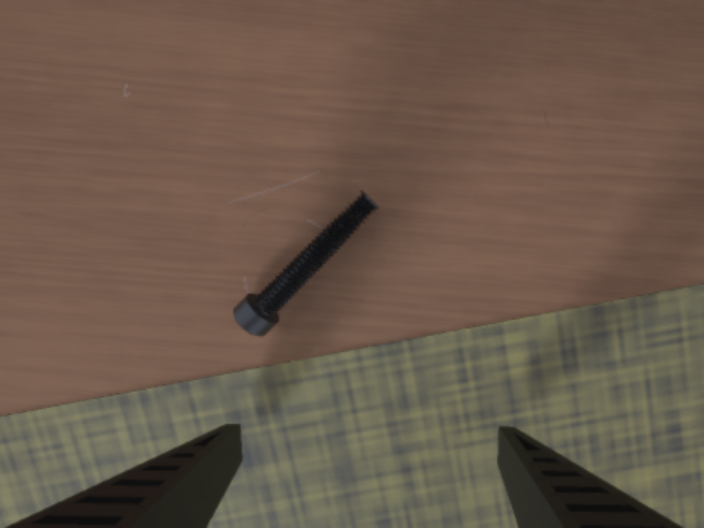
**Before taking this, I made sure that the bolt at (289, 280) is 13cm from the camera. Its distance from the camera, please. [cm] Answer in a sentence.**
The bolt at (289, 280) has a depth from the camera of 13 cm.

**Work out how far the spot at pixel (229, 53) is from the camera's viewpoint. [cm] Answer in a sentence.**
In camera coordinates, the spot at pixel (229, 53) has a depth of 13.4 cm.

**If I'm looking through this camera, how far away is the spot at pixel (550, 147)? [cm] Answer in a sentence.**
The camera sees the spot at pixel (550, 147) at a depth of 12.6 cm.

